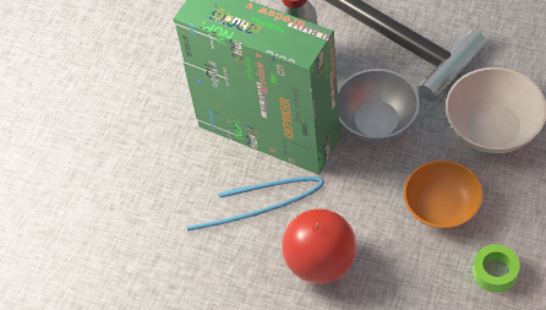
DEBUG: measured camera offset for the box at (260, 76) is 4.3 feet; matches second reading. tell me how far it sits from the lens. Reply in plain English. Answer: It's 4.3 feet, as stated.
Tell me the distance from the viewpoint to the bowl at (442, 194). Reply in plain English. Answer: The depth is 4.6 feet.
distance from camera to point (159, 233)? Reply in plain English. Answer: The camera is 4.6 feet from point (159, 233).
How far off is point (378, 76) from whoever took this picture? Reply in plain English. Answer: 4.8 feet.
